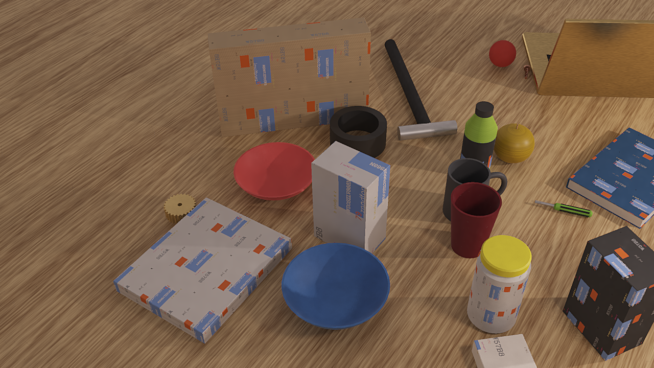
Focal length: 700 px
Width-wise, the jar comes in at 6.9 centimetres.
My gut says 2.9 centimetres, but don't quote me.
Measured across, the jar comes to 6.9 centimetres.
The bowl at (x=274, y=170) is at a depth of 125.5 centimetres.
